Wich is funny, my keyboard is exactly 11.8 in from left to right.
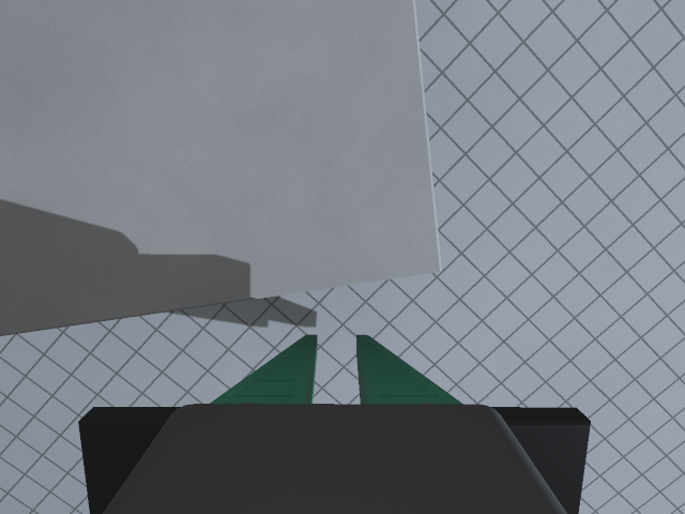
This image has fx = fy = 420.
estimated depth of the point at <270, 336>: 6.2 in
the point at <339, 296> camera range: 6 in
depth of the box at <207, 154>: 4.5 in
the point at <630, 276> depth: 6 in
